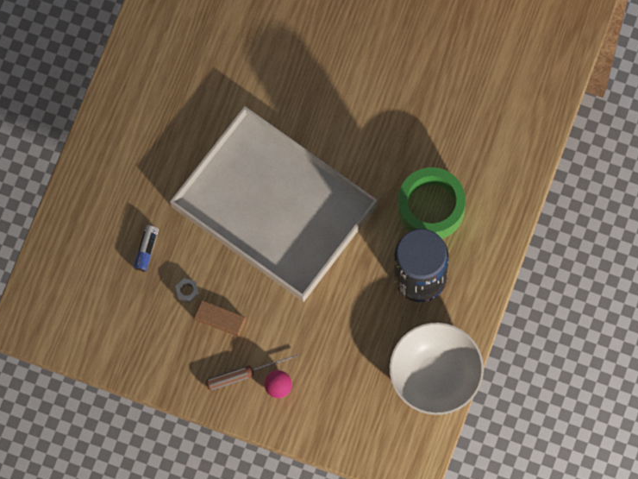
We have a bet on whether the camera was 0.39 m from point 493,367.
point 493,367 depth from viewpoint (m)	4.89
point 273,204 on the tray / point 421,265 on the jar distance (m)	0.31
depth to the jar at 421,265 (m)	4.16
